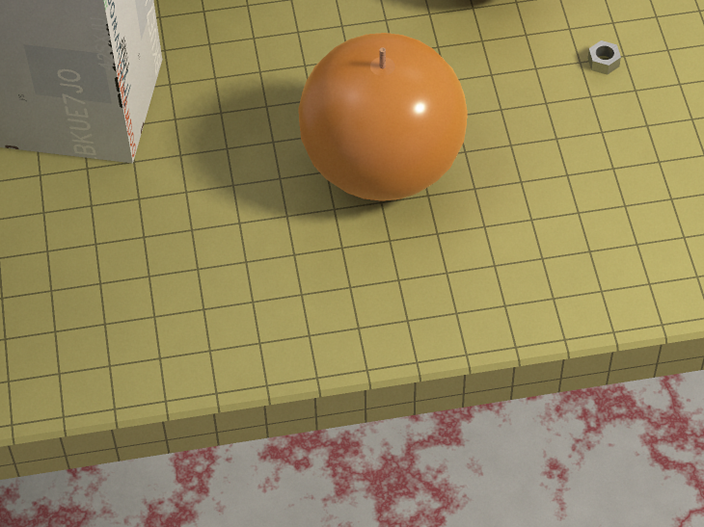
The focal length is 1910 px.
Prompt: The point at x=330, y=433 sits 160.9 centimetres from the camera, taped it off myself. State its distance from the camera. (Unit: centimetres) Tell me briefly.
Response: 160.9cm from the camera.

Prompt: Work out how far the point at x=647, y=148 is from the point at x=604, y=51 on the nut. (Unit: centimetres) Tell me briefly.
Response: I get 5.2cm.

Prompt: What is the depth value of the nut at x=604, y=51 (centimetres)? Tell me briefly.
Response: The depth is 79.9cm.

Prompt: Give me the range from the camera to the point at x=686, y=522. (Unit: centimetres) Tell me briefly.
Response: 155.6cm from the camera.

